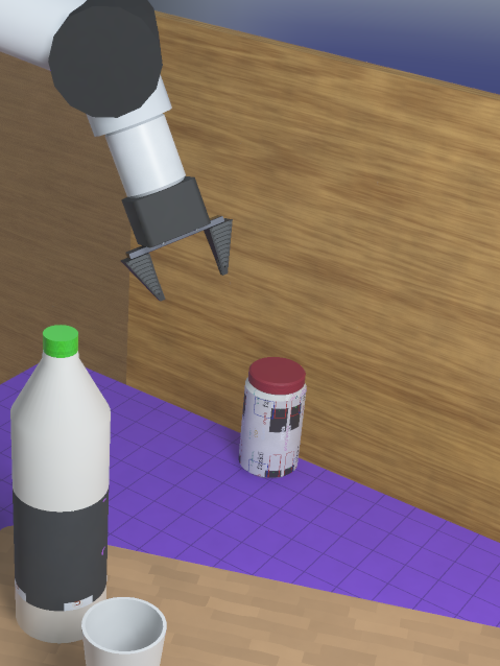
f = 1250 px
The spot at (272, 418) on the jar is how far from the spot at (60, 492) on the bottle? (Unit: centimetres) Approximately 36.7 cm.
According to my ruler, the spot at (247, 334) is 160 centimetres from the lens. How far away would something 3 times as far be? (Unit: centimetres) 480 cm.
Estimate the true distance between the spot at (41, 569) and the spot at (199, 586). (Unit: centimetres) Approximately 18.6 cm.
